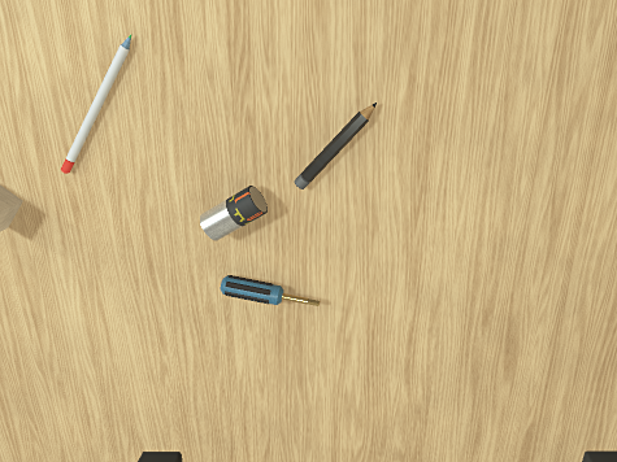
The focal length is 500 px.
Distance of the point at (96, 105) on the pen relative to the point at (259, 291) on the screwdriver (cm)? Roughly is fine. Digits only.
20
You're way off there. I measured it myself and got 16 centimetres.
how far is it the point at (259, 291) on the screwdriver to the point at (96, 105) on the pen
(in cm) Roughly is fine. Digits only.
16
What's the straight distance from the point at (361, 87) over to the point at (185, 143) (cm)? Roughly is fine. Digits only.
12
